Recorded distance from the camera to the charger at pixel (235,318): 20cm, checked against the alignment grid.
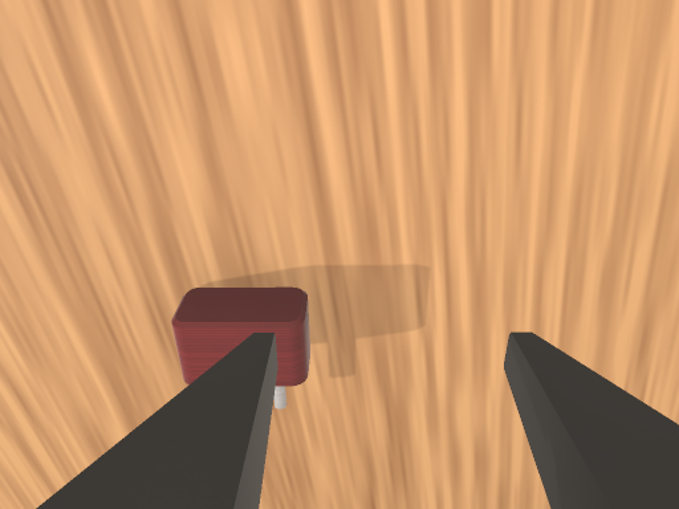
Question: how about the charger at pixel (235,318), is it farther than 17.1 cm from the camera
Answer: Yes.

